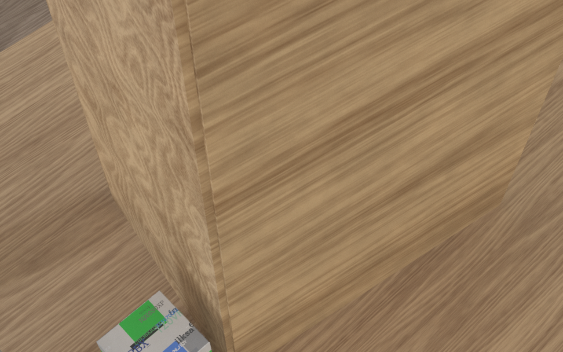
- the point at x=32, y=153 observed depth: 1.007 metres.
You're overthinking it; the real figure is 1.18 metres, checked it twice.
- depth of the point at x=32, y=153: 1.18 metres.
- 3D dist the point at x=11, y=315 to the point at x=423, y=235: 0.53 metres.
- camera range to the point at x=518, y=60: 0.815 metres.
